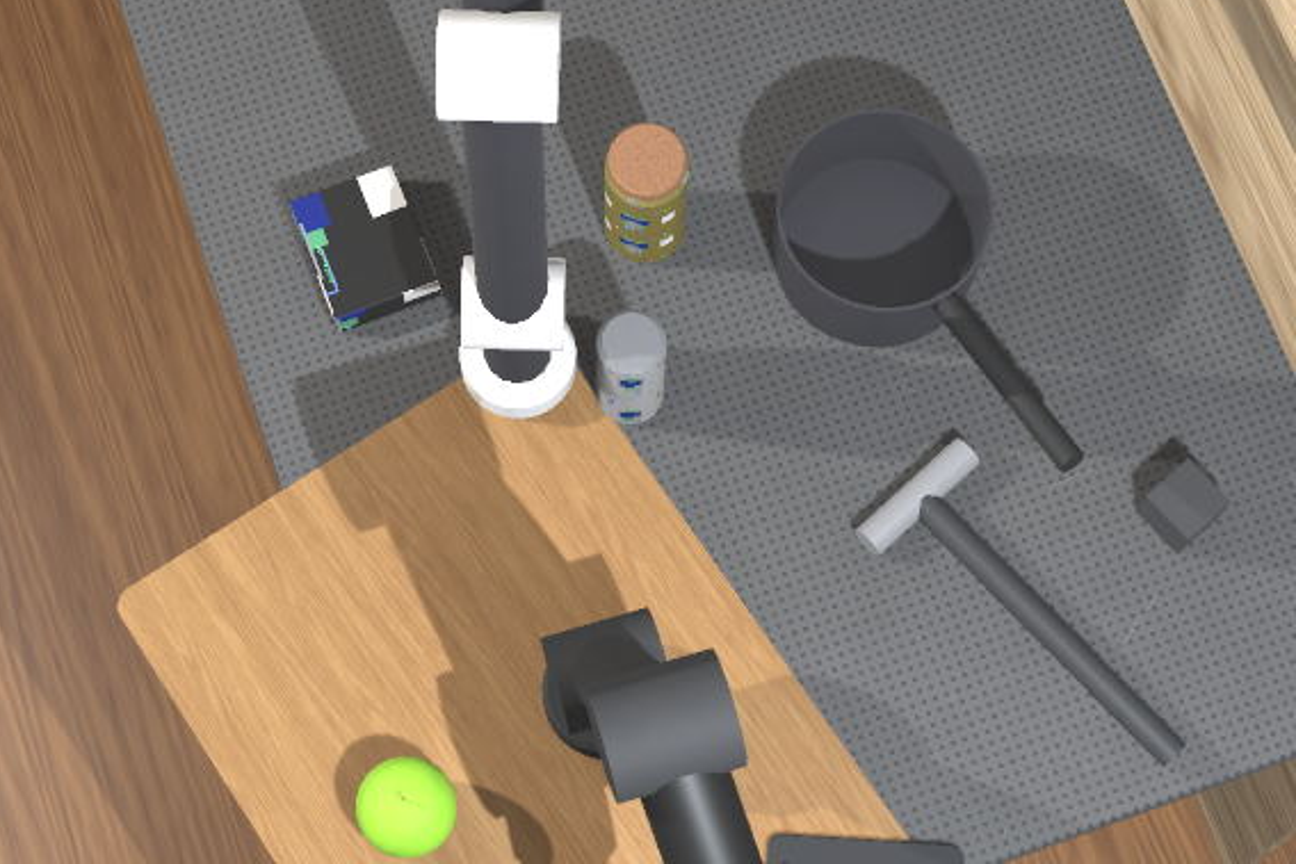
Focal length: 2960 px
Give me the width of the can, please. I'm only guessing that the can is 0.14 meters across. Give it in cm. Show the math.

Distance ≈ 223.4 cm
Edge pixels: (596, 367), (662, 367)
Span in pixels = 662 − 596 = 66 px
Actual span = distance × span in pixels ÷ focal length = 223.4 × 66 ÷ 2960 = 5.0 cm
